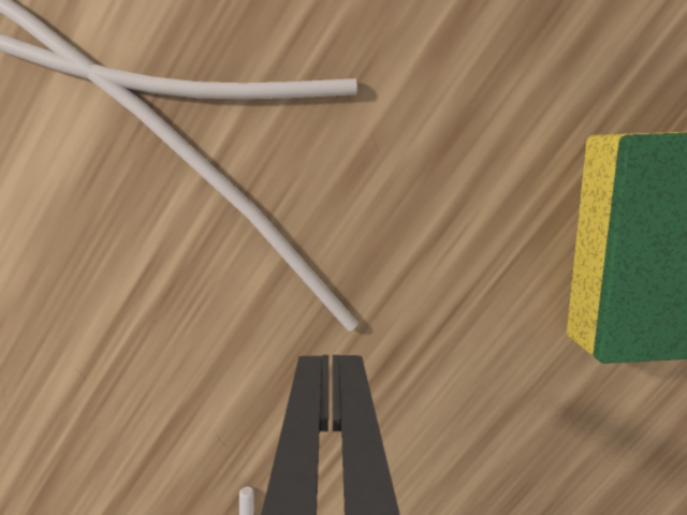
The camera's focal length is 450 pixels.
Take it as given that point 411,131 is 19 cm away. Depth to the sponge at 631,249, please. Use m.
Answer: Measured from the camera, the sponge at 631,249 is 0.178 m away.
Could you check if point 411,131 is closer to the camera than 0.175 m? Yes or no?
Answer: No.
